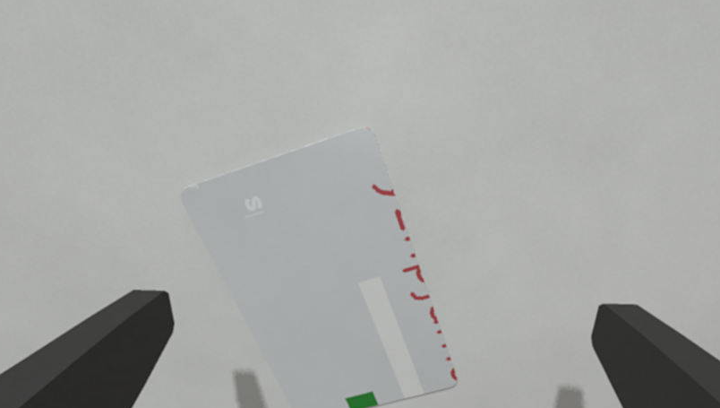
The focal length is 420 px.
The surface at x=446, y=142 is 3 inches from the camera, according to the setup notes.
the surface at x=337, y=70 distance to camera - 3 inches
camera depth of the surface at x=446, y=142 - 3 inches
